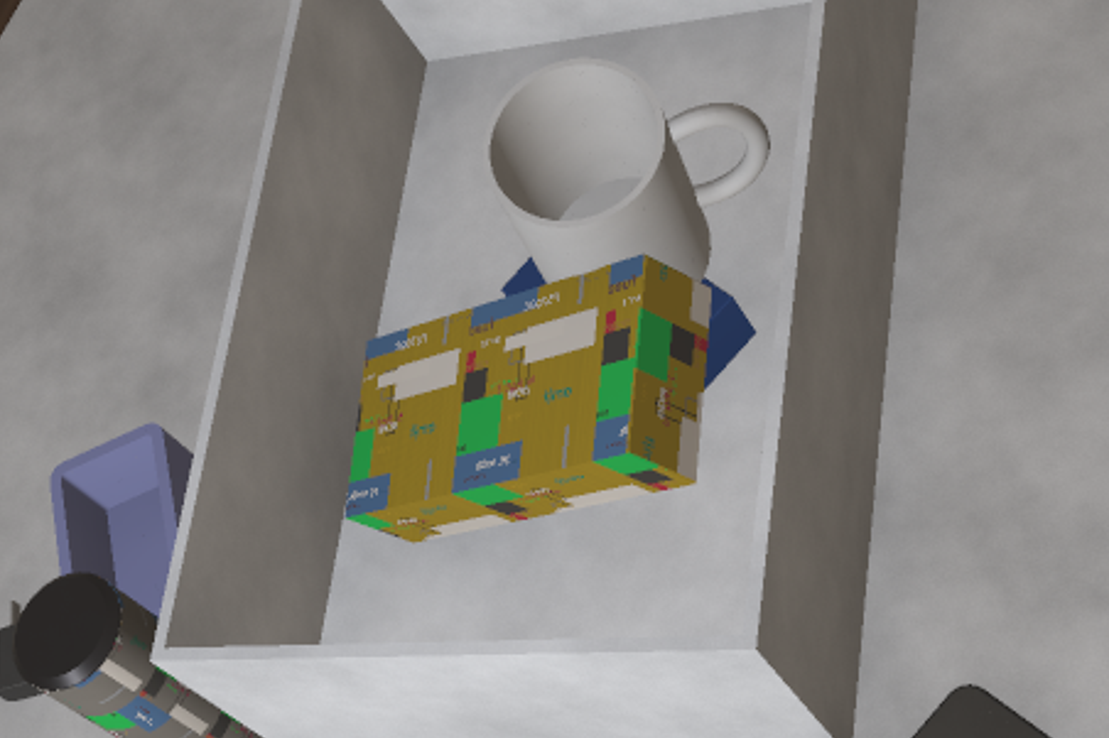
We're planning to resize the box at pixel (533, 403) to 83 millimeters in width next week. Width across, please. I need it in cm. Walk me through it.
Distance ≈ 95.8 cm
Edges: (506, 297), (551, 513)
Size in the image = √((551 - 506)² + (513 - 297)²) = 221 px
Focal length ≈ 2250 px
True size = distance · size in the image / focal length = 95.8 · 221 / 2250 = 9.4 cm
